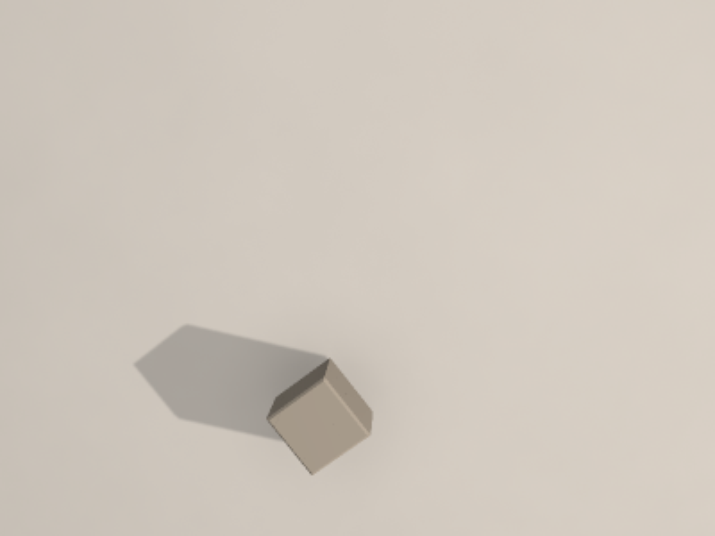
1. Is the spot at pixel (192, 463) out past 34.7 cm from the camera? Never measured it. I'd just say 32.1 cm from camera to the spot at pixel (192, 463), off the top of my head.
Yes.
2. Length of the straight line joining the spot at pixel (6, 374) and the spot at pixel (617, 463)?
About 29.3 cm, straight-line.
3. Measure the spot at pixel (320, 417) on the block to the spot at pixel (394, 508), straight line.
It's about 7.3 cm.
